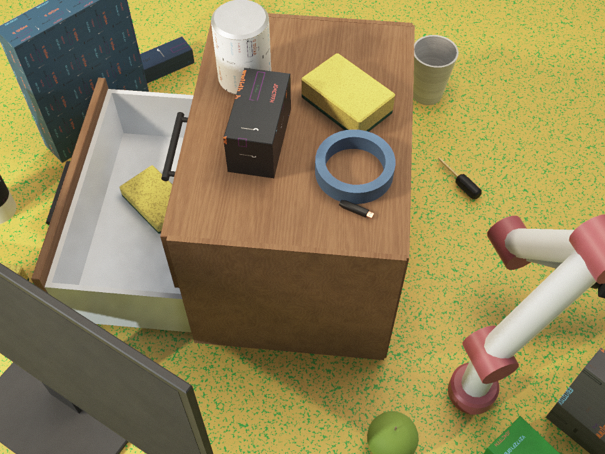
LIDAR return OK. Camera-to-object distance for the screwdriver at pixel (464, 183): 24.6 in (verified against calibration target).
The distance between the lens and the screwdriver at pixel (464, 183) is 24.6 in.
